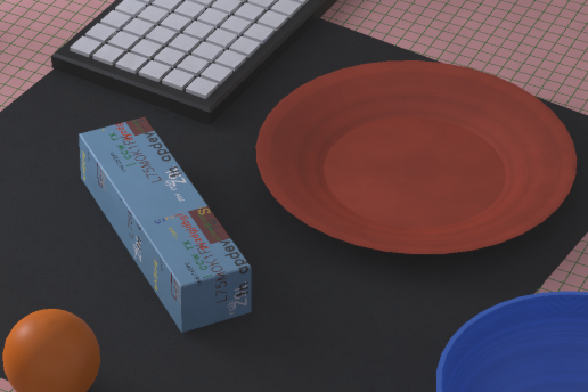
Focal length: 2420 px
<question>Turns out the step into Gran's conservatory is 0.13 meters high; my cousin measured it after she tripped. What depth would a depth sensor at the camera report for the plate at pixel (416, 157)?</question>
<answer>~1.61 meters</answer>
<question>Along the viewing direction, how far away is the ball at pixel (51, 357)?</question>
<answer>~1.38 meters</answer>
